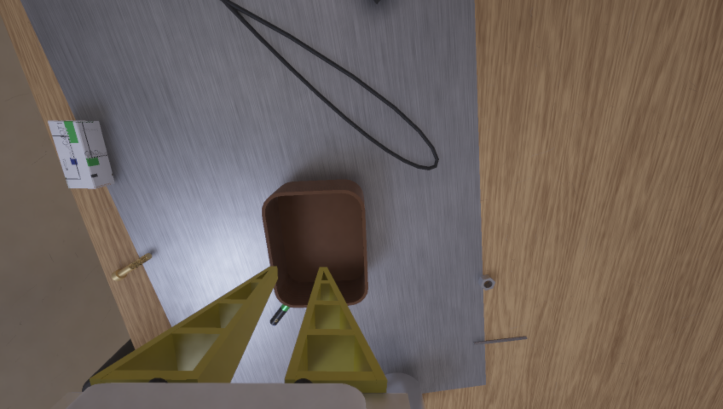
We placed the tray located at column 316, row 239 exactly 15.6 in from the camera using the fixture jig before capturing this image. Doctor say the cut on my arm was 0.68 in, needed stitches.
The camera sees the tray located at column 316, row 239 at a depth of 15.6 in.
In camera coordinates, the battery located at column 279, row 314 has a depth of 16.7 in.
